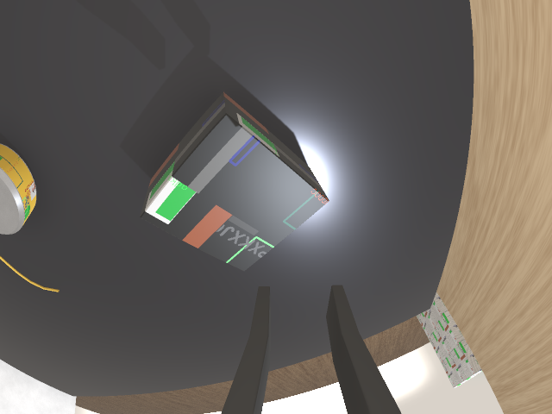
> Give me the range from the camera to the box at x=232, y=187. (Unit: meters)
Measured from the camera, the box at x=232, y=187 is 0.178 metres away.
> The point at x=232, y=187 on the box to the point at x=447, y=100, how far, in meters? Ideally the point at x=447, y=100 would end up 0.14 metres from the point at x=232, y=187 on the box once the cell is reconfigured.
The segment joining the point at x=232, y=187 on the box and the point at x=447, y=100 has a length of 0.223 metres.
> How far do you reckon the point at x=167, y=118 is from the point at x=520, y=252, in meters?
Straight-line distance, the point at x=167, y=118 to the point at x=520, y=252: 0.428 metres.
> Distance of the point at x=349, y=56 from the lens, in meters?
The distance between the lens and the point at x=349, y=56 is 0.186 metres.
